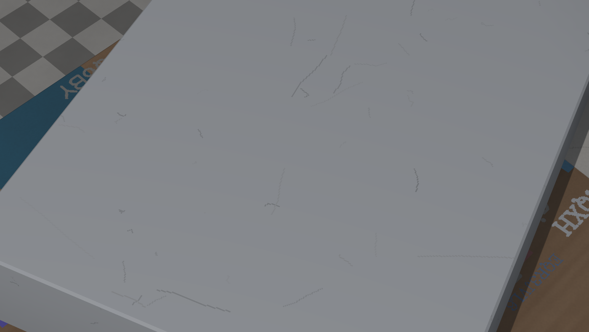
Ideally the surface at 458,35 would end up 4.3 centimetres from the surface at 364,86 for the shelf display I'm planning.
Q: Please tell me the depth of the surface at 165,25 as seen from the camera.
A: 36.2 centimetres
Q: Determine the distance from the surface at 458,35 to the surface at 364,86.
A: 4 centimetres
